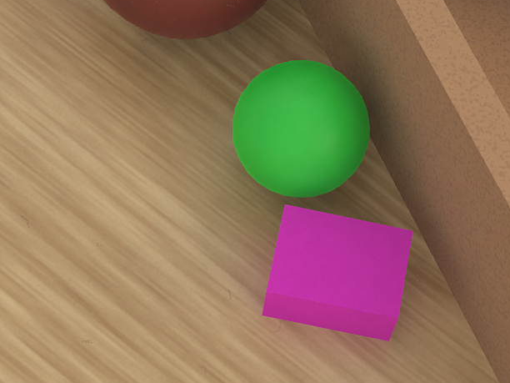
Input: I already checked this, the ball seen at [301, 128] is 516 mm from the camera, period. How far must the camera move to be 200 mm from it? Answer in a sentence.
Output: That would be 316 mm.
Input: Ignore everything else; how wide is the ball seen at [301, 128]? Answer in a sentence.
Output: The physical width of the ball seen at [301, 128] comes out to 47 mm.
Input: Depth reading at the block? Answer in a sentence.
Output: Seen from the camera, the block lies at a depth of 521 mm.
